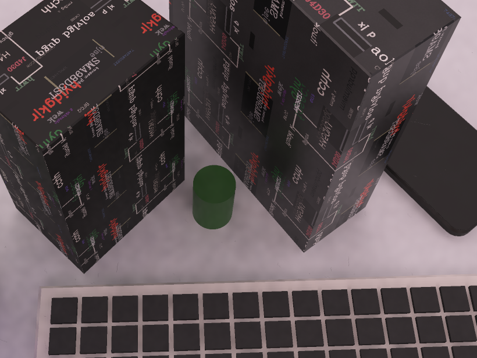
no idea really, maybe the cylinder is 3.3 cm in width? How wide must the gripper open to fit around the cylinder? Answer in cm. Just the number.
2.7
